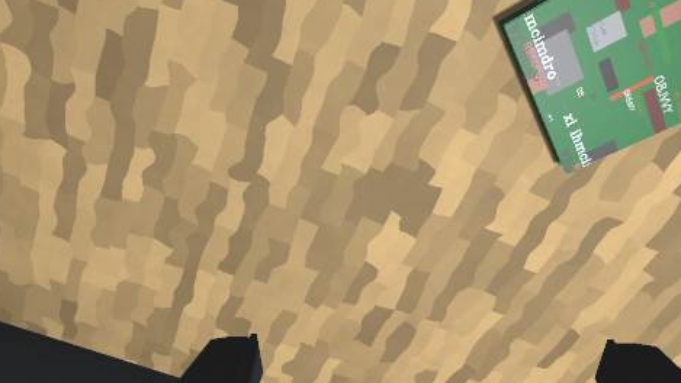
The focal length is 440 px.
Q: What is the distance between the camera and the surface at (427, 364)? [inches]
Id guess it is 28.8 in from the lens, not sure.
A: Around 20.9 in.
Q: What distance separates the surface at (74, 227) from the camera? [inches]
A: Around 18.9 in.
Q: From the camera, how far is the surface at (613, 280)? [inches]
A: Around 17.9 in.
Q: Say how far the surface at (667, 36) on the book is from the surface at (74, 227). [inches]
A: Around 22.3 in.
